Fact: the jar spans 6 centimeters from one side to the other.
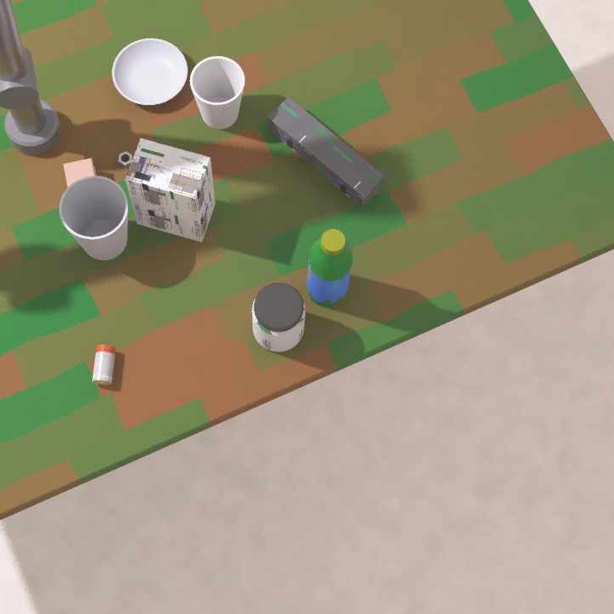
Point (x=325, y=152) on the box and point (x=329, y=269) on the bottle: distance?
21 centimeters
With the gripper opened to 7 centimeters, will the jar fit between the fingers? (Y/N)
Y
